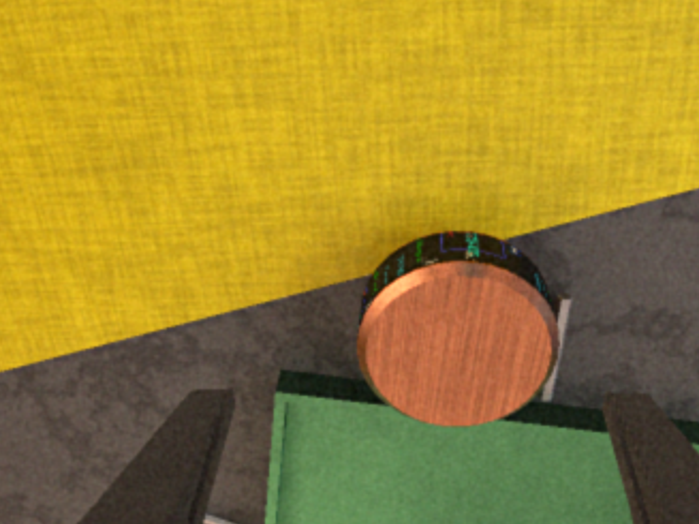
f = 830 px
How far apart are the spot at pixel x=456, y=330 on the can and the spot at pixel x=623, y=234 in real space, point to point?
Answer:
Around 8.3 cm
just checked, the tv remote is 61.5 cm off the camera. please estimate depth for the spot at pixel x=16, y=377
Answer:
Around 41 cm
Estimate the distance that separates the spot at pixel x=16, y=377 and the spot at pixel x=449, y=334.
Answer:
Around 21.7 cm
